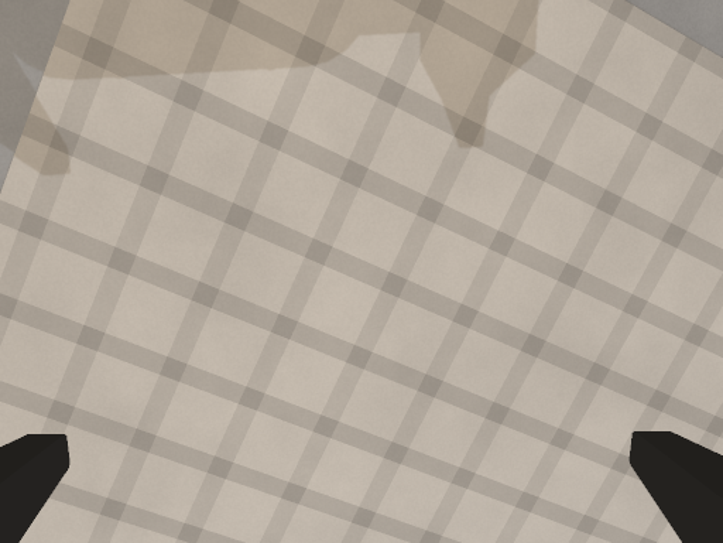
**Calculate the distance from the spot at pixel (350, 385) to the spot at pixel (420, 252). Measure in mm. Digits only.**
48

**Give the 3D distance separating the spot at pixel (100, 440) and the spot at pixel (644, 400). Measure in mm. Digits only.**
180

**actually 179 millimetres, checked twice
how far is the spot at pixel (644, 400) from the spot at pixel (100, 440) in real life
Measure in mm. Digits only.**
179

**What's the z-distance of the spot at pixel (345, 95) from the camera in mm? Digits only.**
168

